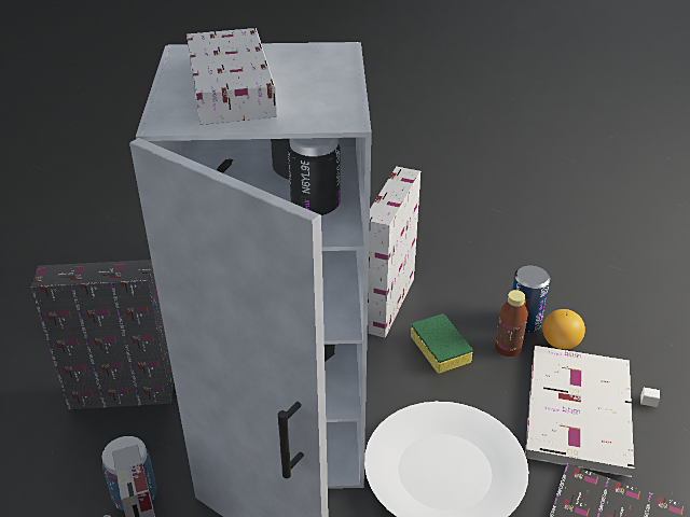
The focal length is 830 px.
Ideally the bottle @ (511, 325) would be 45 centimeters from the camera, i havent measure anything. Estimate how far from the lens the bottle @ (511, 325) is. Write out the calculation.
Physical size ≈ 4.8 cm
Edges: (498, 321), (525, 325)
Apparent size = sqrt((525 - 498)^2 + (325 - 321)^2) = 27 px
Distance = focal length * physical size / apparent size = 830 * 4.8 / 27 = 147.6 cm
